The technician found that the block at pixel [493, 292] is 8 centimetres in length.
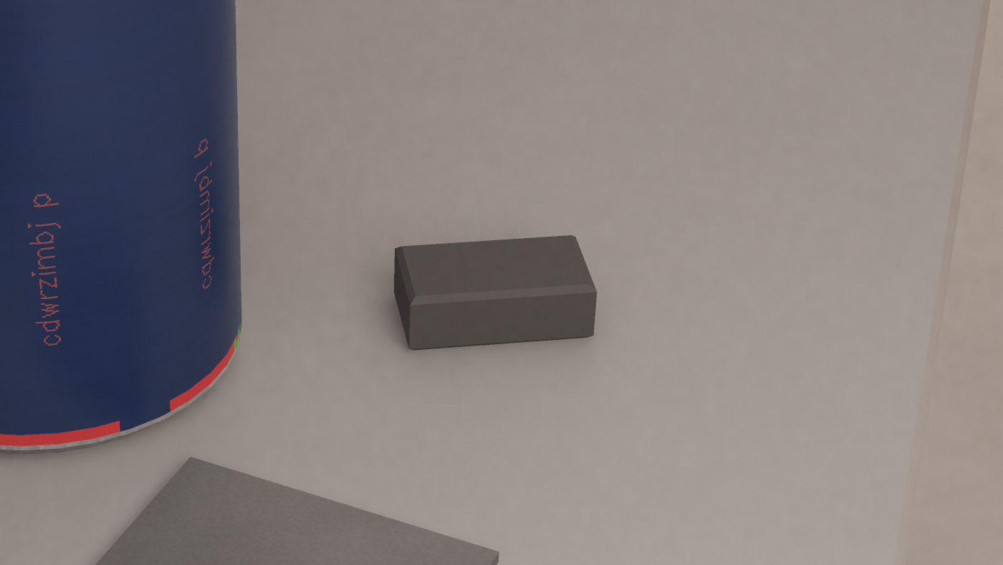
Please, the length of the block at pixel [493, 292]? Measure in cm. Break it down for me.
Real size = 8.0 cm (your figure)
Answer: 8.0 cm
